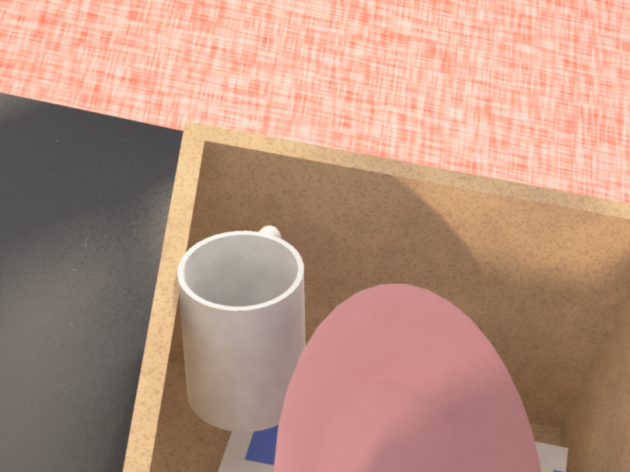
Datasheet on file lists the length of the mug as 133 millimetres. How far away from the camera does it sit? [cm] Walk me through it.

Actual span = 13.3 cm, as given
Edge pixels: (237, 231), (253, 431)
Span in pixels = √((253 − 237)² + (431 − 231)²) = 201 px
Focal length ≈ 1740 px
Distance from the camera = focal length × actual span ÷ span in pixels = 1740 × 13.3 ÷ 201 = 115.1 cm
